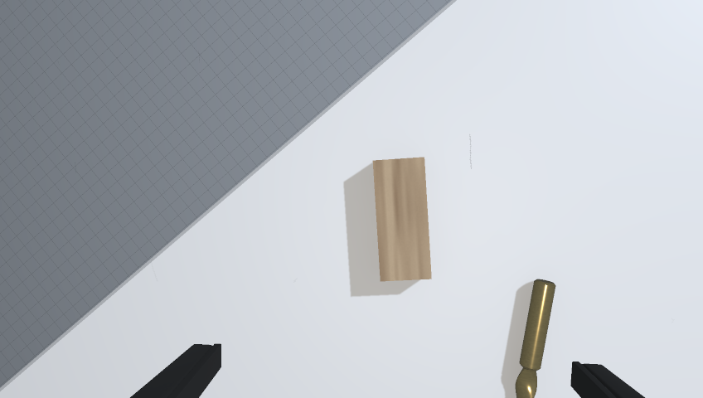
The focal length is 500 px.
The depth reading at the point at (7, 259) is 1133 mm.
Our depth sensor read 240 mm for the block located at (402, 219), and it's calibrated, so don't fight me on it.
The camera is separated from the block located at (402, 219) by 240 mm.
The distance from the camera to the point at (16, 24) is 1130 mm.
